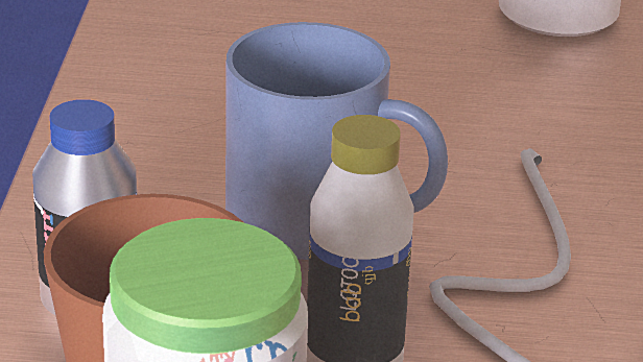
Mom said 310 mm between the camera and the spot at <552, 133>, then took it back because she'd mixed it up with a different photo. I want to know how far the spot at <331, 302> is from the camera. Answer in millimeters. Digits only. 844
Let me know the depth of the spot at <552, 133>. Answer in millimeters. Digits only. 1080
